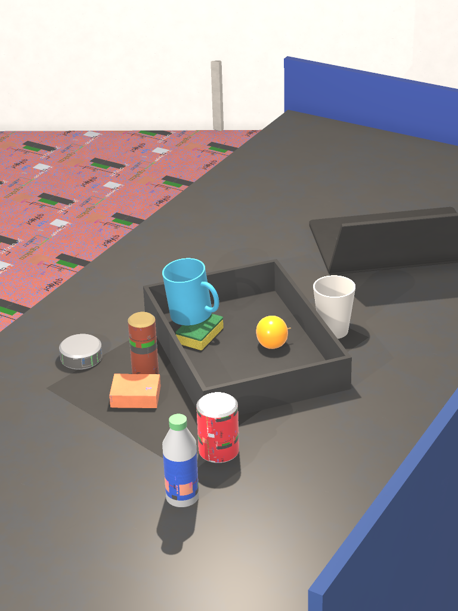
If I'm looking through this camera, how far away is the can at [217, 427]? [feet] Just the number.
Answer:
7.7
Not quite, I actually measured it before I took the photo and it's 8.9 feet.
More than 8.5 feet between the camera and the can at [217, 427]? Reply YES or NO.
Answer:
YES.
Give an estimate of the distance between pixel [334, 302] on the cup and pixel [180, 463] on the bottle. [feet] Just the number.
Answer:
2.2
